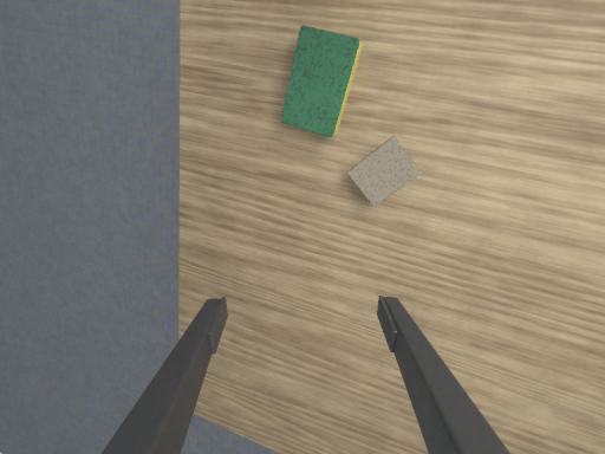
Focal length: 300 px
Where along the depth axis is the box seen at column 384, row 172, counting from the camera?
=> Roughly 0.355 m from the viewpoint.
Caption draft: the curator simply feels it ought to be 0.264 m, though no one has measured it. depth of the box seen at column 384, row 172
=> 0.355 m.
